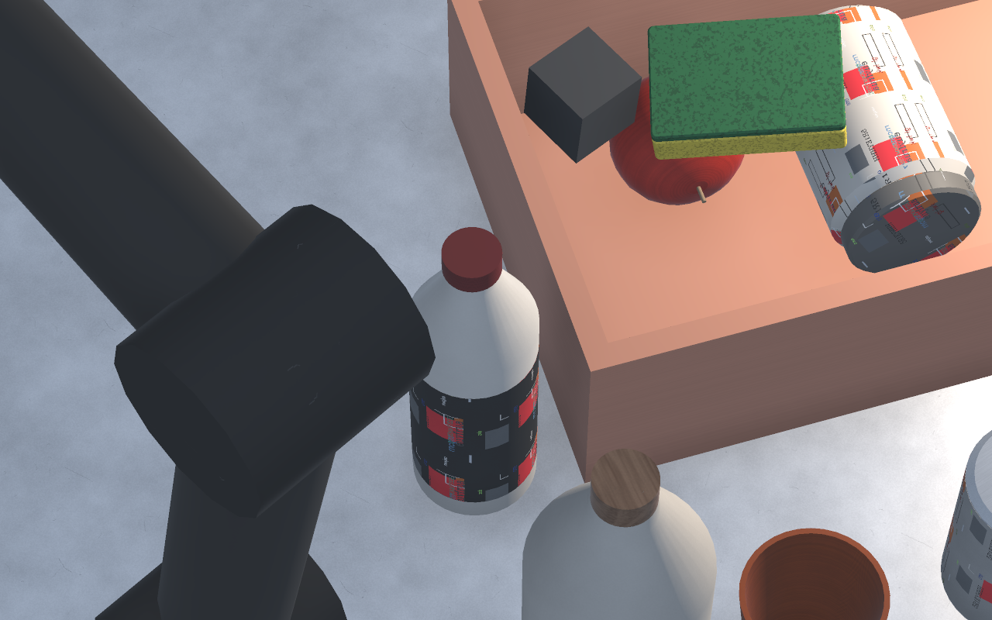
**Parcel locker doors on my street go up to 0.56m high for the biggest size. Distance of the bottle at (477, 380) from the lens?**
1.53m

